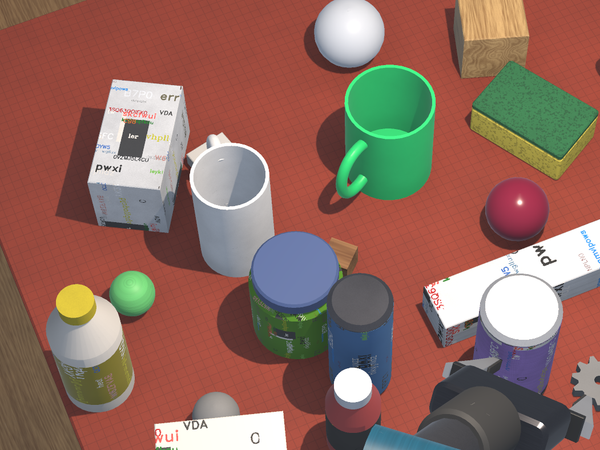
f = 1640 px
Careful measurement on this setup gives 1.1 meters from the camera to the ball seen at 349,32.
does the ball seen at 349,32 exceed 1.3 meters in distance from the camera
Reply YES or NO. NO
